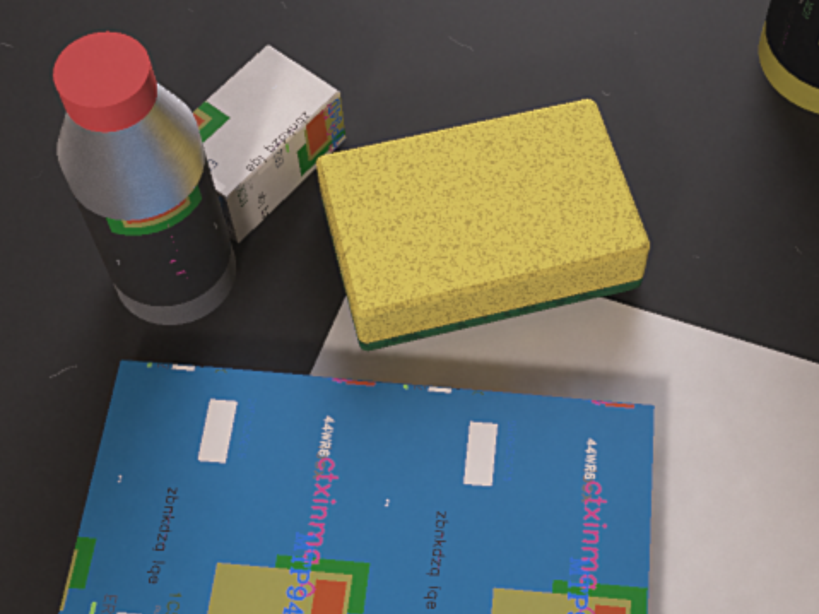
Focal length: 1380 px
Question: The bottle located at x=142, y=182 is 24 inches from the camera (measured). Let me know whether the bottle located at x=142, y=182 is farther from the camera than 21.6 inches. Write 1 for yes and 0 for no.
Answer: 1

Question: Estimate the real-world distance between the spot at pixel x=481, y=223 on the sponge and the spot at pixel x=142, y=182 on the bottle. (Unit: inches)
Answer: 6.9 inches

